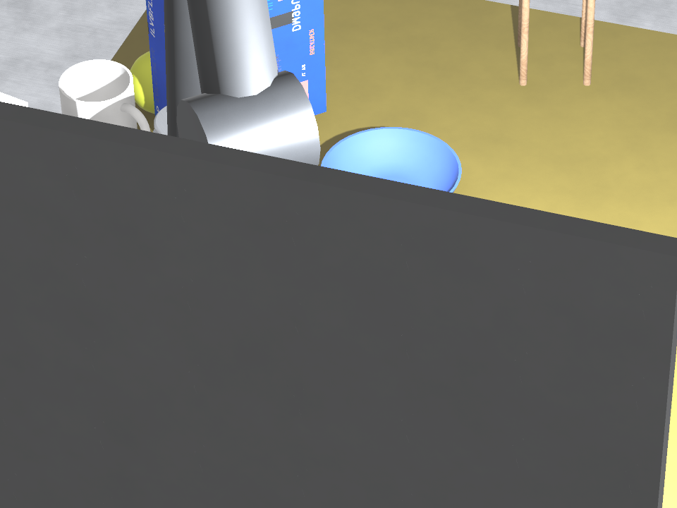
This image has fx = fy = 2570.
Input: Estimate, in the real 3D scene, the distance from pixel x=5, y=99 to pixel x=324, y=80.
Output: 0.4 meters.
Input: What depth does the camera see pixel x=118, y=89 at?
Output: 2.82 meters.
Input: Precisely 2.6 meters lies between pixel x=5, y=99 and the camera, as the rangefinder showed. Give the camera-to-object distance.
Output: 2.6 meters.
